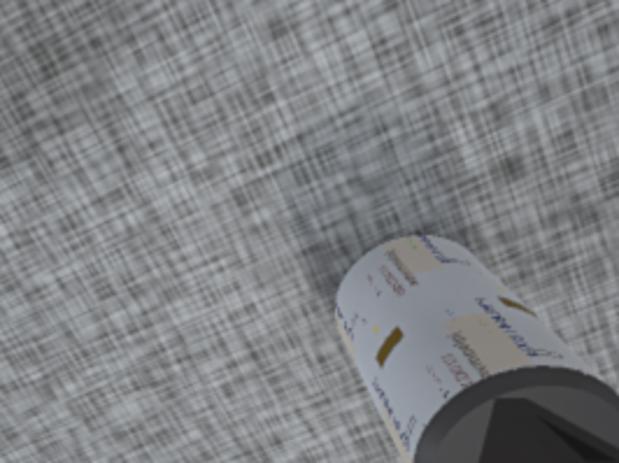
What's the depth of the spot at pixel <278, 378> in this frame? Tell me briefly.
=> Along the camera's viewing axis, the spot at pixel <278, 378> is 35.1 centimeters out.
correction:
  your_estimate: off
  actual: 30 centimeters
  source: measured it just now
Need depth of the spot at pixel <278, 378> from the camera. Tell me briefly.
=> Along the camera's viewing axis, the spot at pixel <278, 378> is 30 centimeters out.
